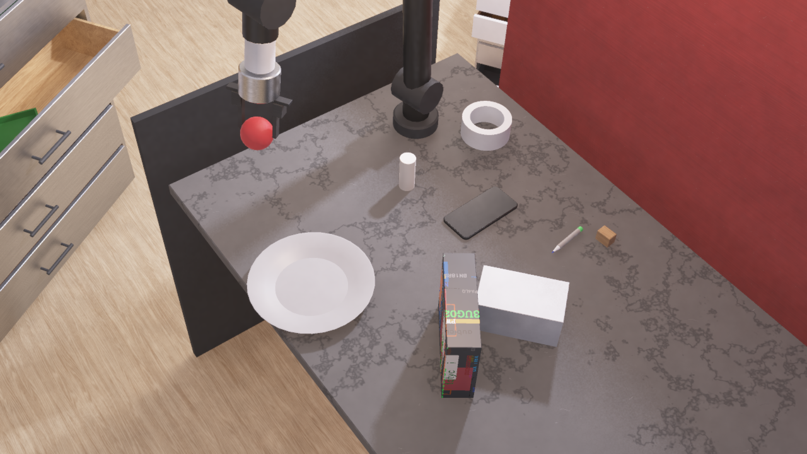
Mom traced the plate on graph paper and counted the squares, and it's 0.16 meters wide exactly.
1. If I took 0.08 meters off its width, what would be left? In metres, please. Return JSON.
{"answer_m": 0.08}
